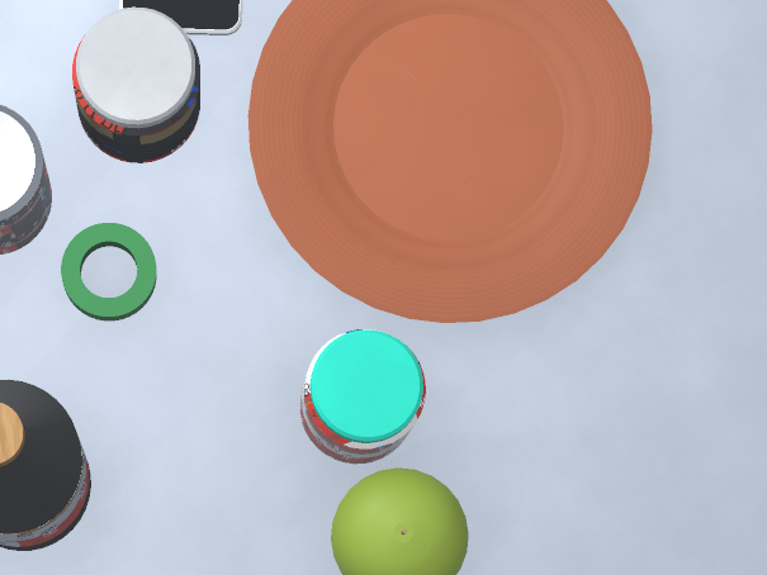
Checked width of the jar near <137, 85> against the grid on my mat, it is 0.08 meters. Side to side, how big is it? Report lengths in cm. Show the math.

Physical size ≈ 8.0 cm (given)
No estimate is needed, so the answer is 8.0 cm.
